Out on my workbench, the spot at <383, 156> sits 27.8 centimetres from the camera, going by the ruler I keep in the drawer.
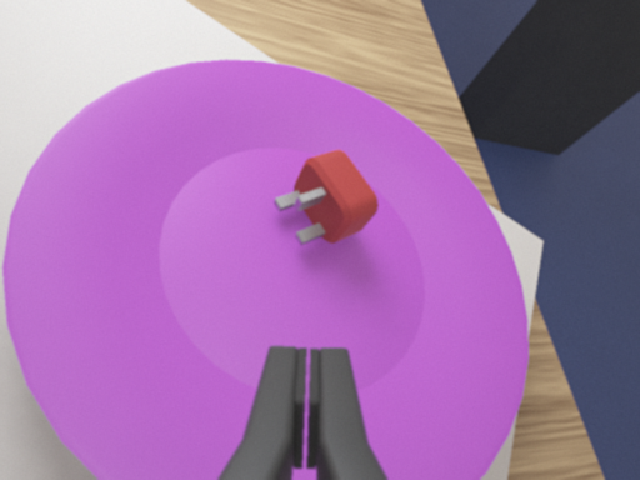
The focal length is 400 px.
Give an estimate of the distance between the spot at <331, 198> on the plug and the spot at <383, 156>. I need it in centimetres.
8.5 centimetres
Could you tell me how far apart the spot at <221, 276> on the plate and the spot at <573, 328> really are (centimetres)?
169.5 centimetres
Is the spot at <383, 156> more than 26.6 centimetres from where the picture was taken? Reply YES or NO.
YES
